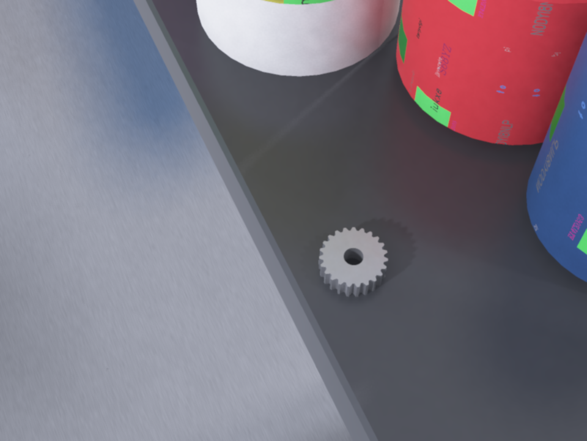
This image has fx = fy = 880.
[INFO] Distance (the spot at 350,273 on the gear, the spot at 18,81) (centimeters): 104
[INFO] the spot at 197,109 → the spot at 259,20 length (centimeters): 4.8
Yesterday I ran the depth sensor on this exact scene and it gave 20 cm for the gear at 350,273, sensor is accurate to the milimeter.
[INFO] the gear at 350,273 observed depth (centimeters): 20
